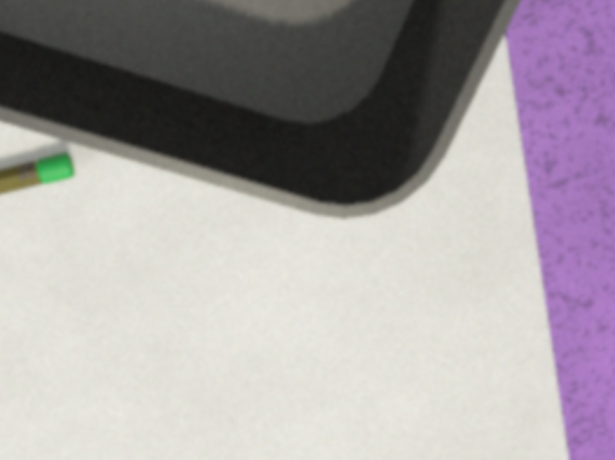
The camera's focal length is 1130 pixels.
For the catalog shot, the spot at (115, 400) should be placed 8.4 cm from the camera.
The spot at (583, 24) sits 34.2 cm from the camera.
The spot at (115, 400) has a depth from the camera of 37.7 cm.
